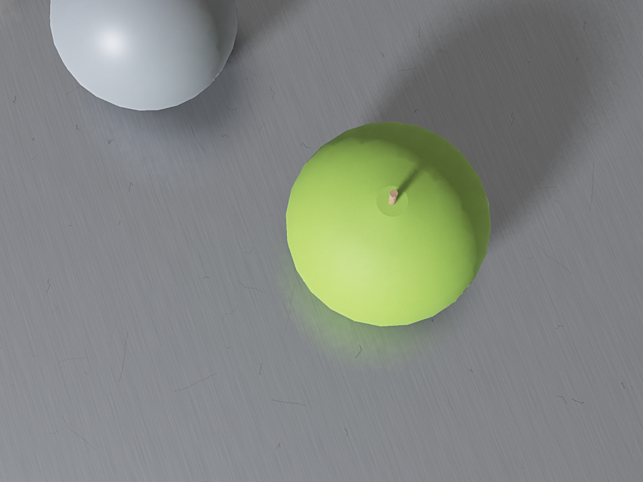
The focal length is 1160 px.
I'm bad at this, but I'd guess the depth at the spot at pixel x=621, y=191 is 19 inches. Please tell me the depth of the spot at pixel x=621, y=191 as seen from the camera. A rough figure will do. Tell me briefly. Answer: Estimated at 17 inches.
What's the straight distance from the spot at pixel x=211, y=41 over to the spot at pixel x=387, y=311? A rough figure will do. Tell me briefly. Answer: Approximately 4 inches.
